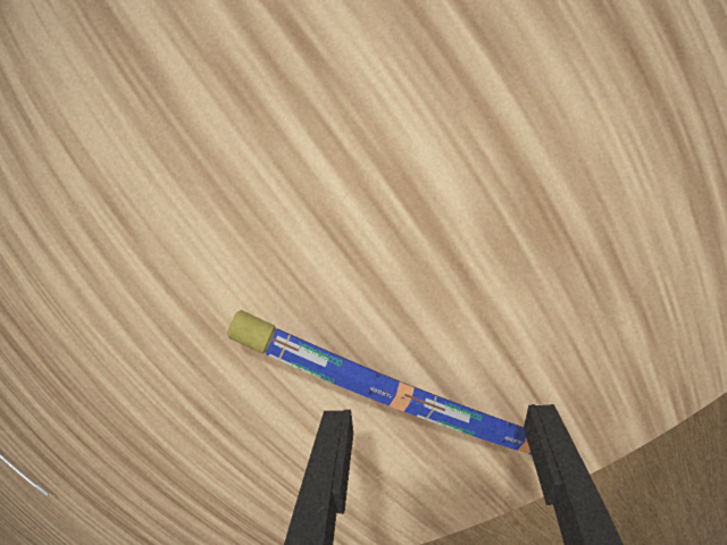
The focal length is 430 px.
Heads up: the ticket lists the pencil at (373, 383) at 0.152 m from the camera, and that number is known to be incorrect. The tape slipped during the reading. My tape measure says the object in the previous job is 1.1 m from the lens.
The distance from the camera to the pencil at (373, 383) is 0.131 m.
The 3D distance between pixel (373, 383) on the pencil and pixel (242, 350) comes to 0.046 m.
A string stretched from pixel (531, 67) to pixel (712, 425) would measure 1.405 m.
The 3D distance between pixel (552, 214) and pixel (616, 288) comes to 0.035 m.
